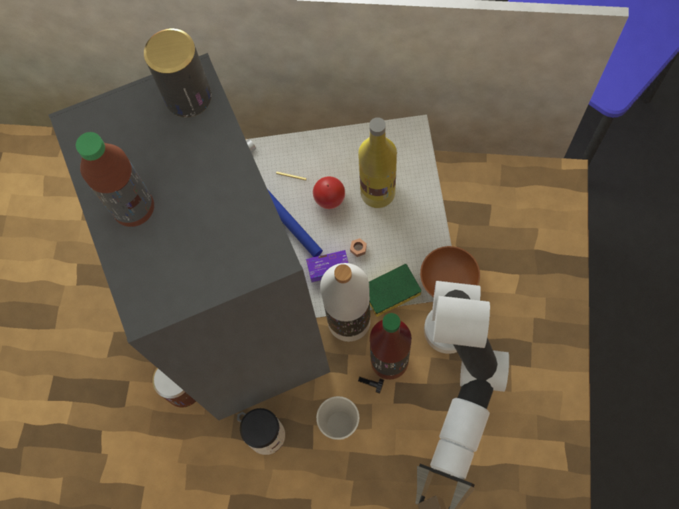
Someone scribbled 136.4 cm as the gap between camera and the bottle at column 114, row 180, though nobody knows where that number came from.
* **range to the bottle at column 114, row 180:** 100.2 cm
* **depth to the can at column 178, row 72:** 106.8 cm
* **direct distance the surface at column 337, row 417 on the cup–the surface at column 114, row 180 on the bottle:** 82 cm
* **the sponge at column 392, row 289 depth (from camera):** 171.7 cm
